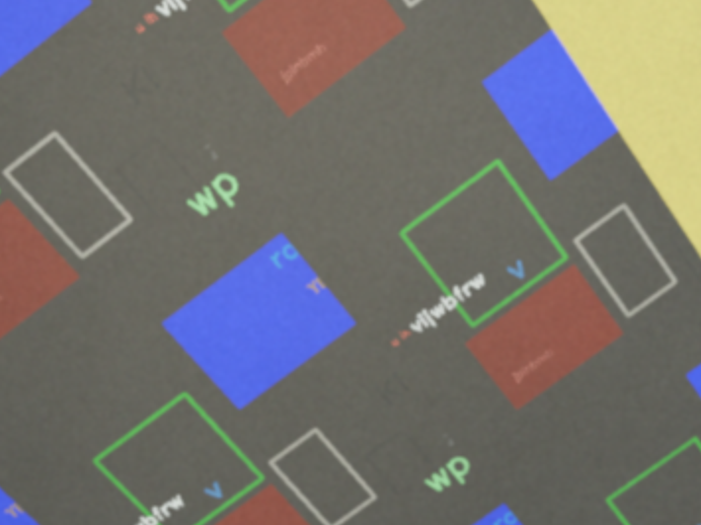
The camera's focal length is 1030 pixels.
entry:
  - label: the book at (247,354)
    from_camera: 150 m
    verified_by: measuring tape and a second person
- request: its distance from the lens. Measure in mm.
150 m can't be right. It looks like about 147 mm.
